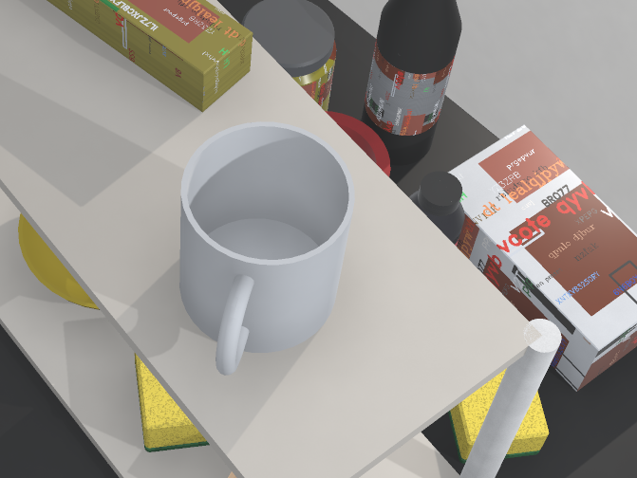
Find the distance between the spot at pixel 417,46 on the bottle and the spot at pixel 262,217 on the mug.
~0.258m

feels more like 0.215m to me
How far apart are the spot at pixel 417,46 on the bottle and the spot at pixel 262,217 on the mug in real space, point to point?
~0.258m

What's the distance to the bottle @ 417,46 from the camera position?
~1.003m

